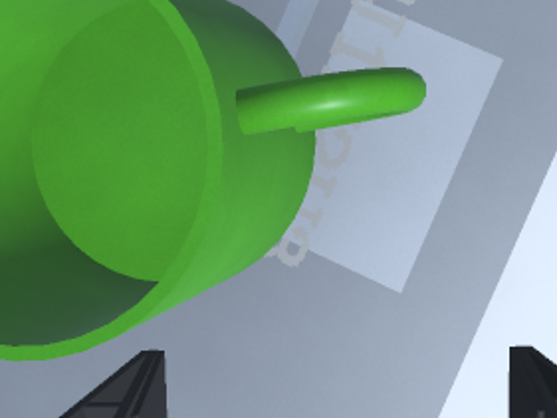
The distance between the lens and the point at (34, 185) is 0.3 m.
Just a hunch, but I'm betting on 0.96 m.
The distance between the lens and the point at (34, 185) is 0.3 m.
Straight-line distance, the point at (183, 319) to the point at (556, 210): 0.109 m.
